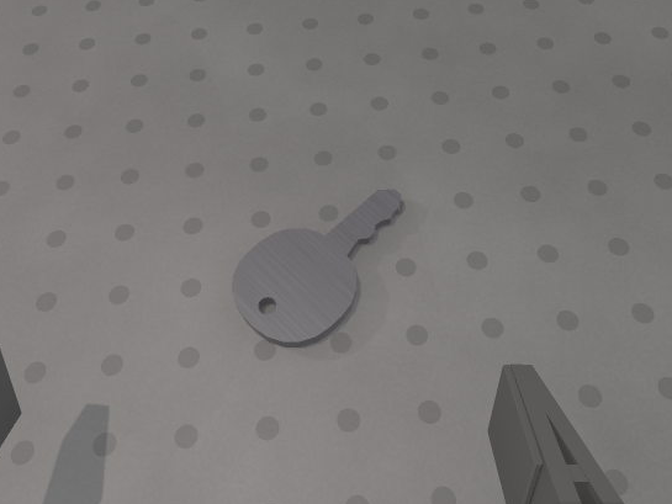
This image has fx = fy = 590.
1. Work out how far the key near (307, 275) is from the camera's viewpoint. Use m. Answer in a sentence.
The range from the camera to the key near (307, 275) is 0.132 metres.
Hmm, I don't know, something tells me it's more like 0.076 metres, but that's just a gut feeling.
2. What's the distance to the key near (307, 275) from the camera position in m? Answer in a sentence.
The distance from the camera to the key near (307, 275) is 0.132 metres.
